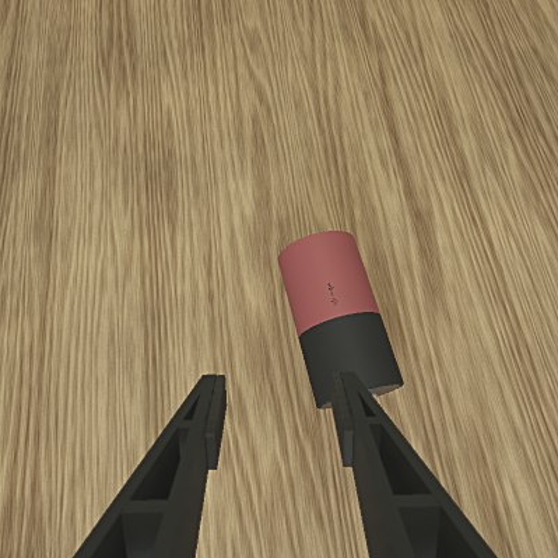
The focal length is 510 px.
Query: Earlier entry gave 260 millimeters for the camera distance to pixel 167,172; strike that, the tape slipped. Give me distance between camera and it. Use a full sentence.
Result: The camera is separated from pixel 167,172 by 247 millimeters.
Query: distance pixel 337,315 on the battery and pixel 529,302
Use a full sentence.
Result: From pixel 337,315 on the battery to pixel 529,302 it is 89 millimeters.
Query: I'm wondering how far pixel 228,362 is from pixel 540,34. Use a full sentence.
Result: Measured in 3D, the distance from pixel 540,34 to pixel 228,362 is 236 millimeters.
